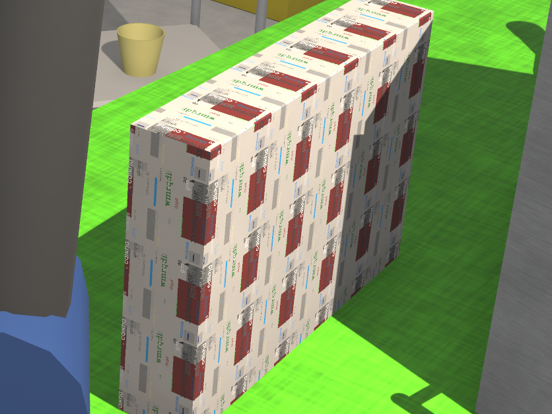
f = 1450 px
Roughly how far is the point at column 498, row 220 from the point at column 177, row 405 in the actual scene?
Straight line: 38.3cm.

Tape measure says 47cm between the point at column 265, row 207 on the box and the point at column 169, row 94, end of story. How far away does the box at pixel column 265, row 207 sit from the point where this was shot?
Depth: 85.7cm.

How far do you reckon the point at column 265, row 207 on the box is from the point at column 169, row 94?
I get 47cm.

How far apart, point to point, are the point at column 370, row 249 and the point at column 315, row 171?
I get 14.4cm.

